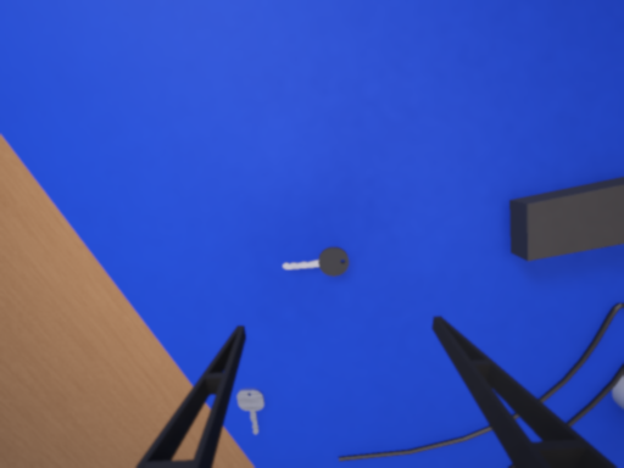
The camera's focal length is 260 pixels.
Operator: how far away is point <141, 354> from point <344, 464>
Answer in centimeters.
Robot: 130.1
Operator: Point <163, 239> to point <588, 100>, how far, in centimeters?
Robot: 33.6
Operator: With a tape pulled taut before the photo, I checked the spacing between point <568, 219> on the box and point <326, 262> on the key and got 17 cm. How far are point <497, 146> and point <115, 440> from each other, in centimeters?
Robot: 197.8
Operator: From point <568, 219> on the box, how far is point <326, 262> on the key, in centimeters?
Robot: 17
